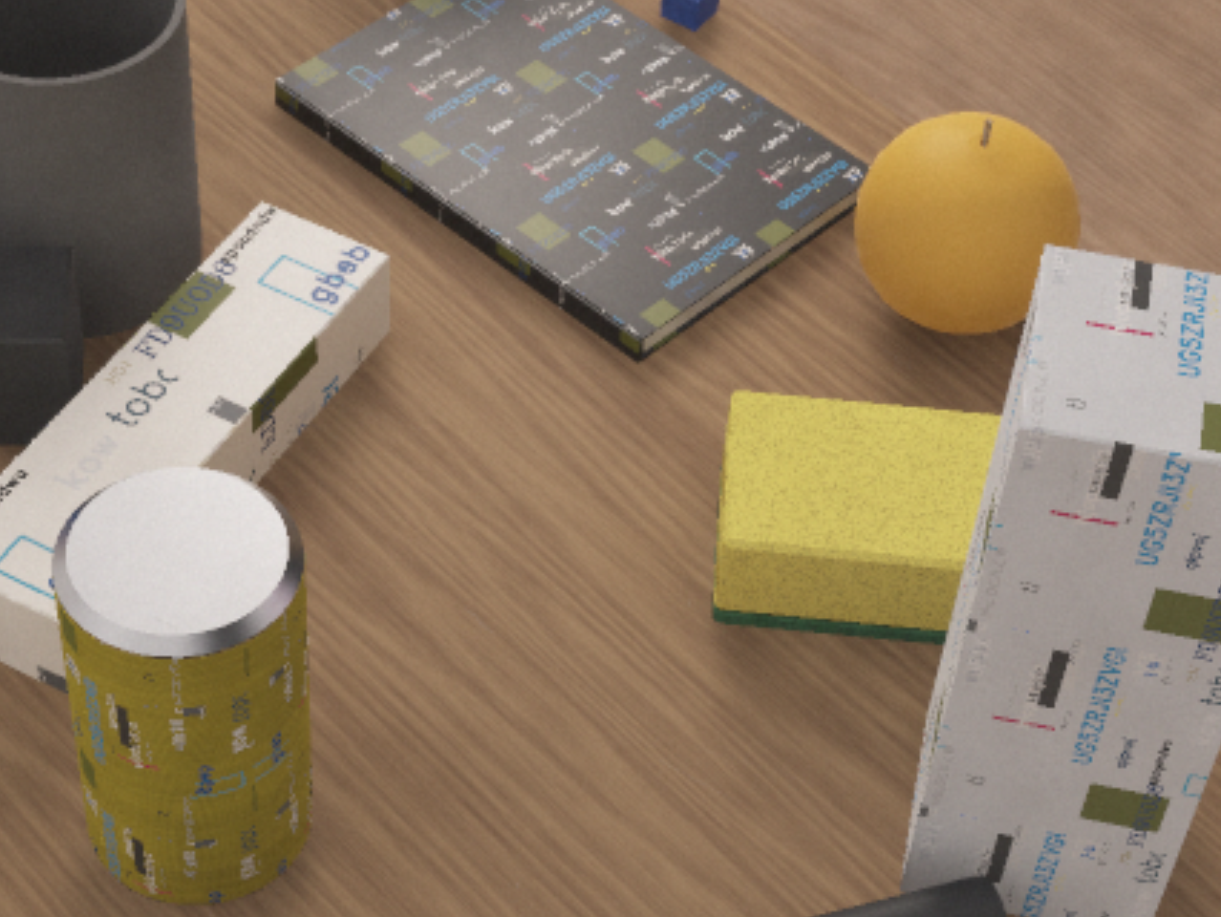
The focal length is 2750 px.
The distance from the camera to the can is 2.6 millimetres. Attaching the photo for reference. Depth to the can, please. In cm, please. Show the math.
2.6 millimetres can't be right, so I'll go by the picture.
Physical size ≈ 6.3 cm
Endpoints: (70, 690), (308, 682)
Apparent size = sqrt((308 - 70)^2 + (690 - 682)^2) = 238 px
Depth = focal length * physical size / apparent size = 2750 * 6.3 / 238 = 72.8 cm
